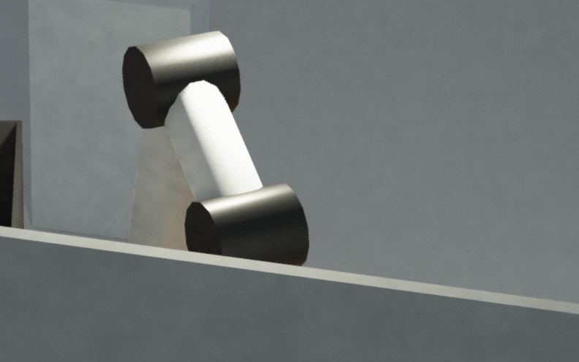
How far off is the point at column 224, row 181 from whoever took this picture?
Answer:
2.59 m.
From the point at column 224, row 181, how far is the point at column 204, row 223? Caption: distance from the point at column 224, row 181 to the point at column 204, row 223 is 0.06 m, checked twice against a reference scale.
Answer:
0.06 m.
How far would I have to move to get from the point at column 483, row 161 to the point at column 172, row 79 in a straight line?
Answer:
2.71 m.
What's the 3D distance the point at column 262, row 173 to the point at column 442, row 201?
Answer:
0.43 m.
